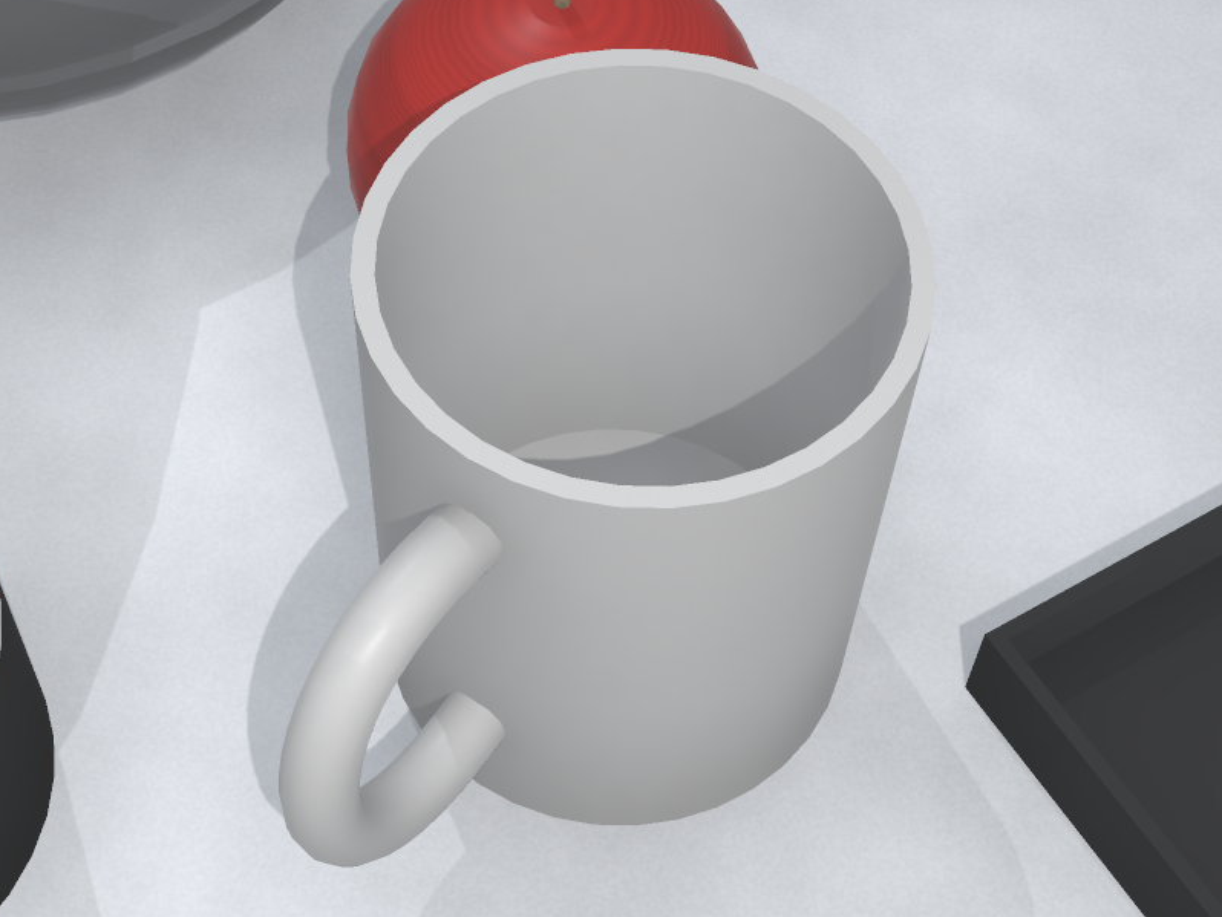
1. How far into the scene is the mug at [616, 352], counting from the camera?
0.341 m
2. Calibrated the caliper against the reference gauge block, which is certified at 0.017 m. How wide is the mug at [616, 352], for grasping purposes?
0.066 m
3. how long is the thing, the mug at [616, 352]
0.111 m
